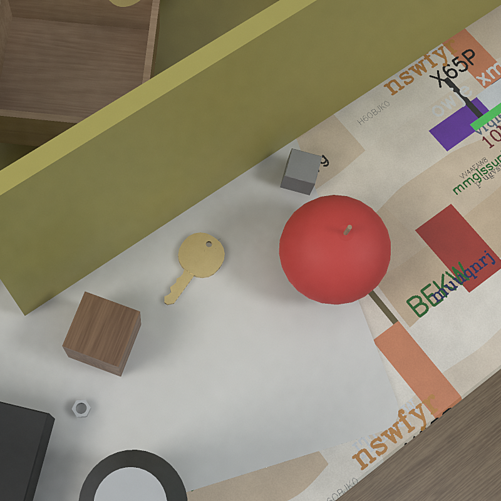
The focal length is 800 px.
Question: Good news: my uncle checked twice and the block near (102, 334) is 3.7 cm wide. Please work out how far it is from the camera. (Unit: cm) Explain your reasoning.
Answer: Actual span ≈ 3.7 cm (your figure)
Edge pixels: (72, 321), (132, 345)
Span in the image = √((132 − 72)² + (345 − 321)²) = 65 px
Depth = focal length × actual span ÷ span in the image = 800 × 3.7 ÷ 65 = 45.5 cm
